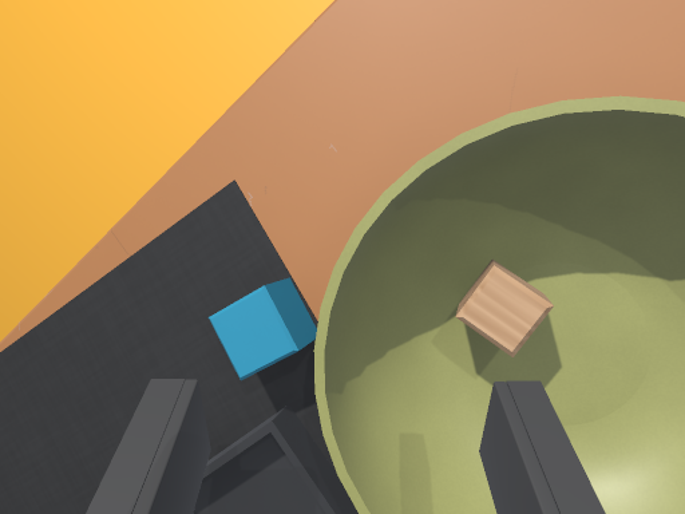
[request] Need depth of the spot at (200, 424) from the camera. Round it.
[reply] Around 9 cm.
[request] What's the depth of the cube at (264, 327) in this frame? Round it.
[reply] Around 16 cm.
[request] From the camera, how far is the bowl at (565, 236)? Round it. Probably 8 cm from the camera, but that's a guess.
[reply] Around 16 cm.
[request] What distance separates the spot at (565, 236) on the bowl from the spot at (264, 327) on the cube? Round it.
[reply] Around 10 cm.
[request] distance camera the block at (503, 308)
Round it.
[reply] Around 14 cm.
